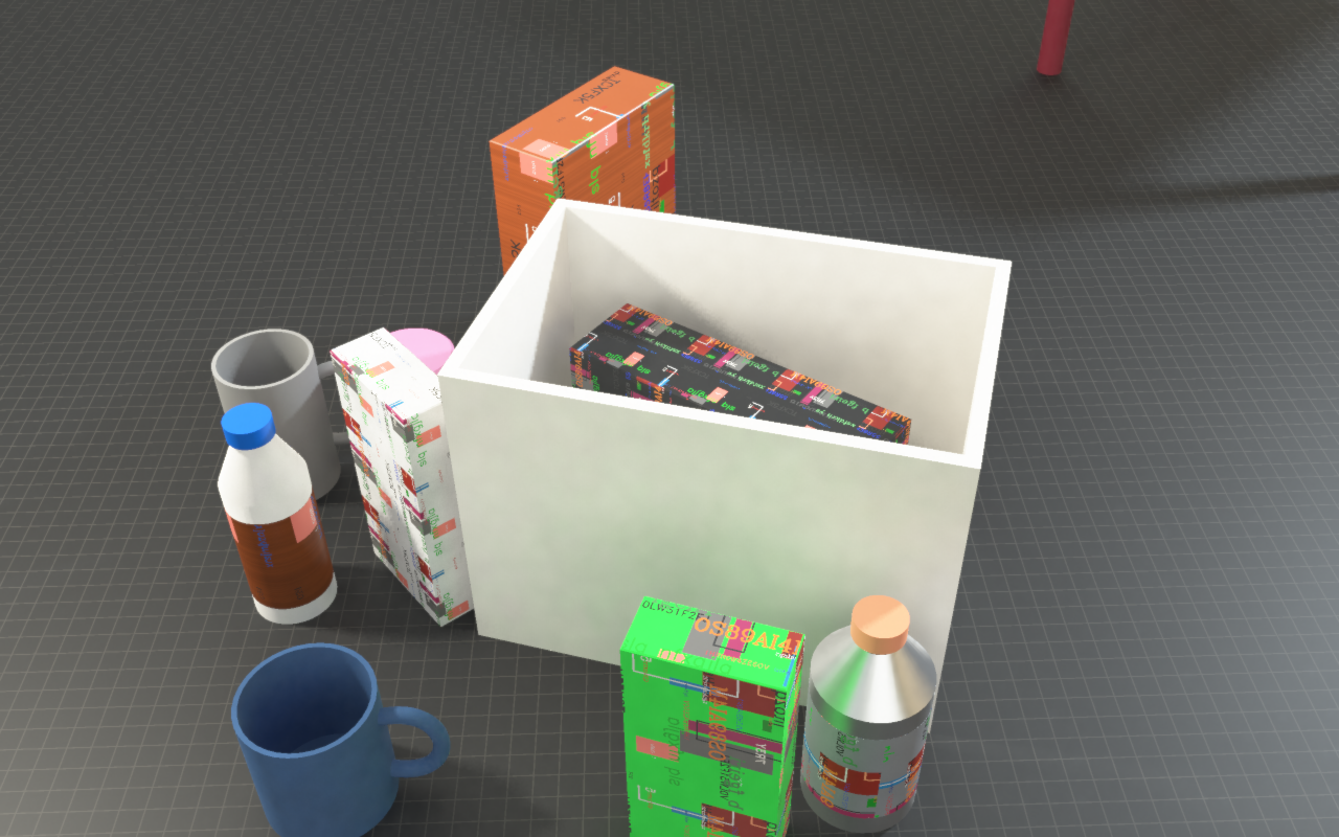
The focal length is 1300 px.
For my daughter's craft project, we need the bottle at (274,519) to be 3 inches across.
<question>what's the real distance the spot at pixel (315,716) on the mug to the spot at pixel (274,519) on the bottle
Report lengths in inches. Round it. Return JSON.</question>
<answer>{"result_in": 5}</answer>
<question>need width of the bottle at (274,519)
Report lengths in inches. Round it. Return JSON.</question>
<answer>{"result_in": 2}</answer>
